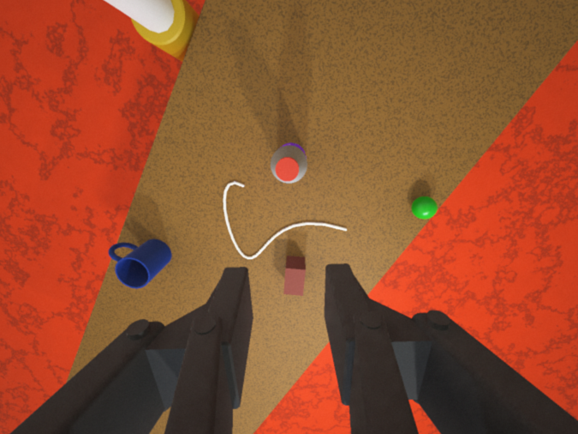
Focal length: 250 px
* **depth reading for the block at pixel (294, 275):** 49 centimetres.
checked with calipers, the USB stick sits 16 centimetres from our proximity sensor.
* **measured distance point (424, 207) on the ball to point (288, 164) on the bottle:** 28 centimetres.
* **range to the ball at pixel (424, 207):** 44 centimetres.
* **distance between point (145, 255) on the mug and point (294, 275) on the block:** 29 centimetres.
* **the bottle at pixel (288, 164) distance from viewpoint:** 31 centimetres.
